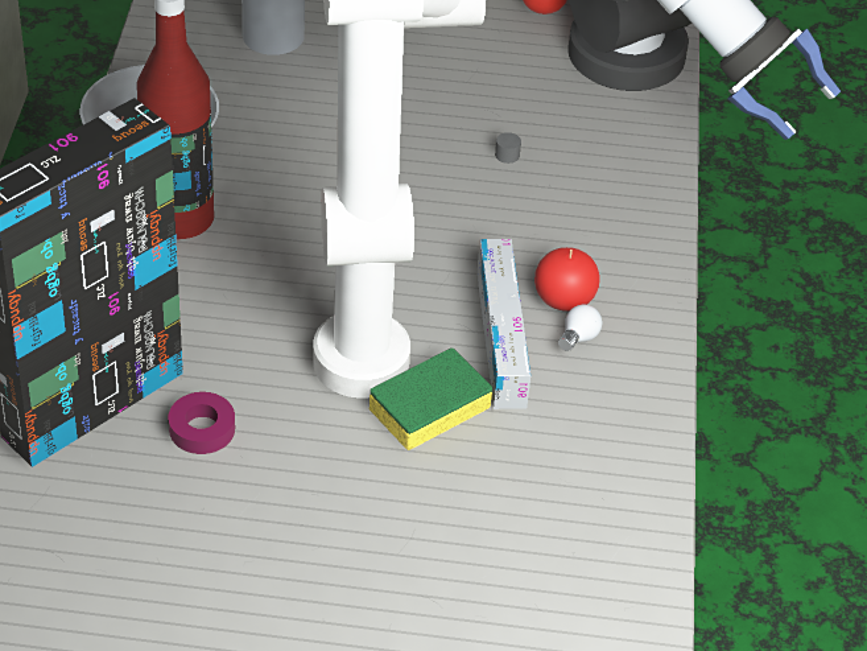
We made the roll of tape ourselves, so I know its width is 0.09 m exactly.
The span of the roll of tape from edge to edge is 0.09 m.
